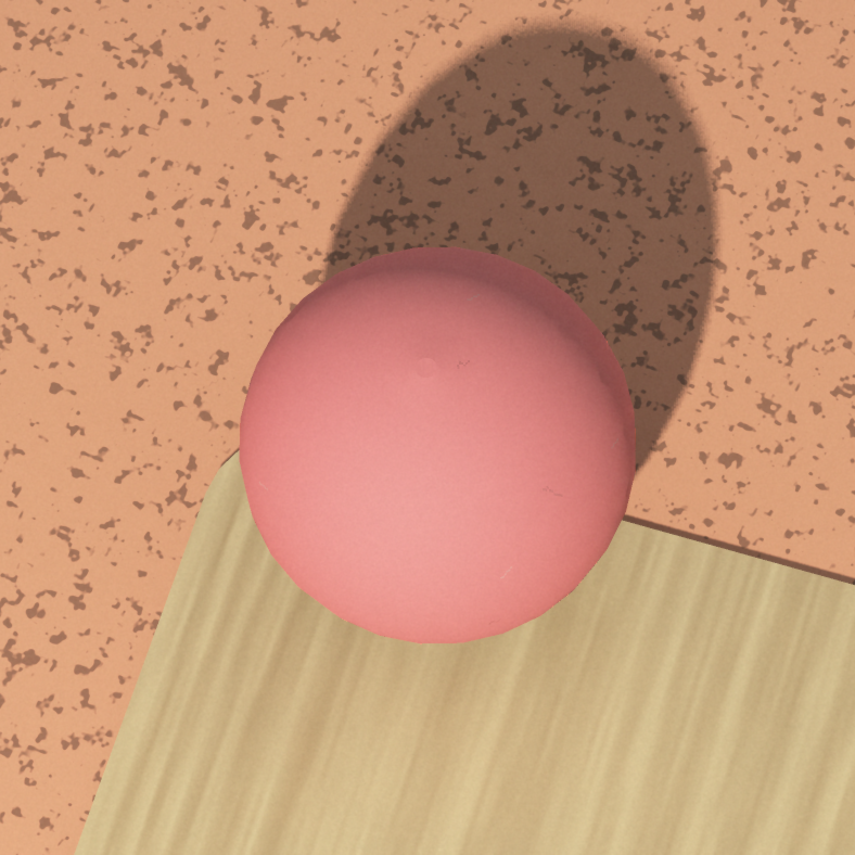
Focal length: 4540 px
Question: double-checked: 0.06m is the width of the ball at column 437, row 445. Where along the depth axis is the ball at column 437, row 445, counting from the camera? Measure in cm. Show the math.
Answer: Physical span ~ 6.0 cm (as stated)
Opposite edges: (240, 445), (635, 445)
Span in pixels = 635 - 240 = 395 px
Distance = focal length * physical span / span in pixels = 4540 * 6.0 / 395 = 69.0 cm
